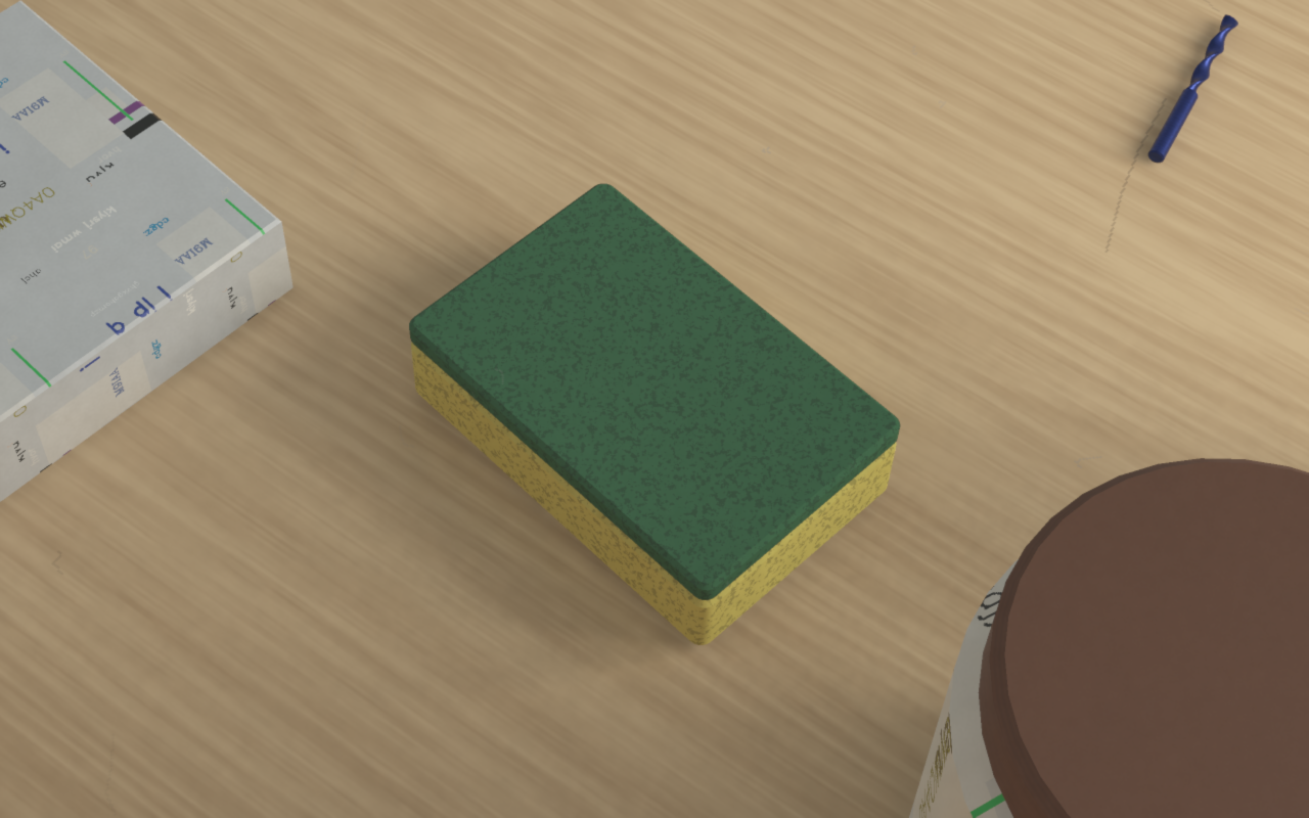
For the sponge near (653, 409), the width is 0.062 meters.
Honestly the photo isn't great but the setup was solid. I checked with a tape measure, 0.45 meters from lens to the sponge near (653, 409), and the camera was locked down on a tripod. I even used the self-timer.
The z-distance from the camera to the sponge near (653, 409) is 0.45 meters.
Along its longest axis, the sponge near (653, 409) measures 0.092 meters.
